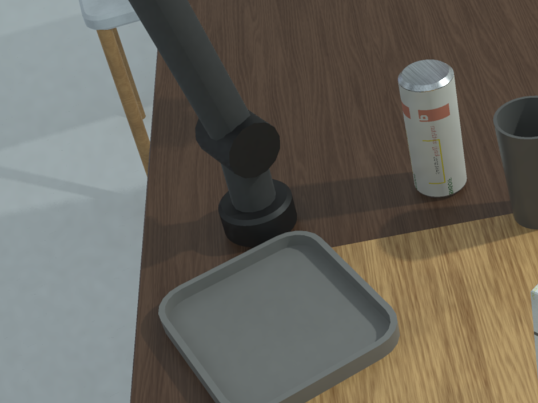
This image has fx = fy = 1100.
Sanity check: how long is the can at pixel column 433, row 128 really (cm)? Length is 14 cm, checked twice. 14 cm
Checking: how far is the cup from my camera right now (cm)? 97.9 cm
